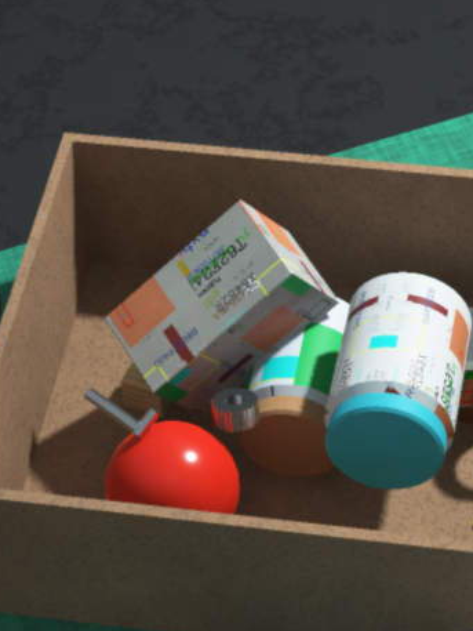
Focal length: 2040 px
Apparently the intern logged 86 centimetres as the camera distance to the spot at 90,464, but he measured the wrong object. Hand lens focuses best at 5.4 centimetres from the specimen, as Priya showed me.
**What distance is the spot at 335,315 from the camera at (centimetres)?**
around 131 centimetres

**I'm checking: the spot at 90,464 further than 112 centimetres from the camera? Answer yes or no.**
yes

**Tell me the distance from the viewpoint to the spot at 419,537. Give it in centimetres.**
around 113 centimetres

